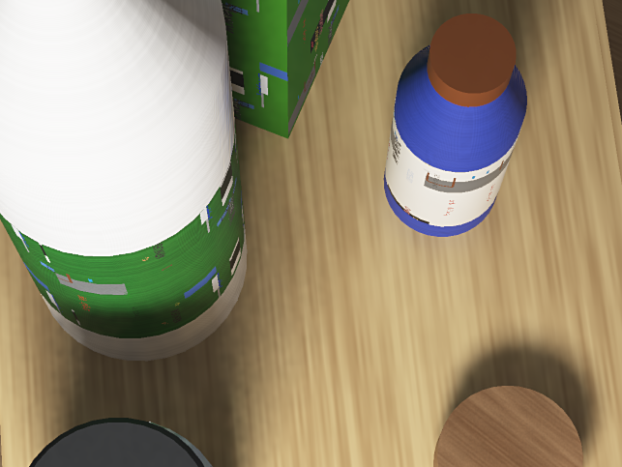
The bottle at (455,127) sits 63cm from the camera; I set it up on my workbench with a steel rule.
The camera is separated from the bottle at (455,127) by 63cm.
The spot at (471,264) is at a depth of 73.3cm.
